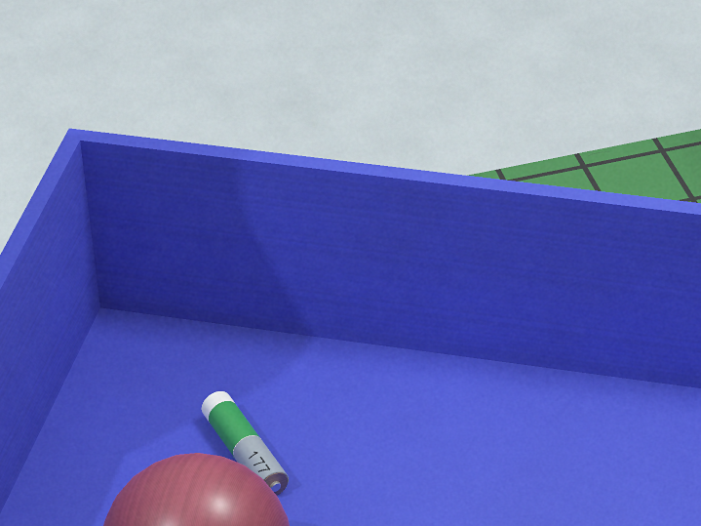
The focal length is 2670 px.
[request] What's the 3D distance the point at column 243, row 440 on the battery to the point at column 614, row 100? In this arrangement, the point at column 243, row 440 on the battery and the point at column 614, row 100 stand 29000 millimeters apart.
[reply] Roughly 1333 millimeters. The 29000 millimeters figure must have the wrong number or unit.
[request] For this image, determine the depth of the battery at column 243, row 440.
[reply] 852 millimeters.
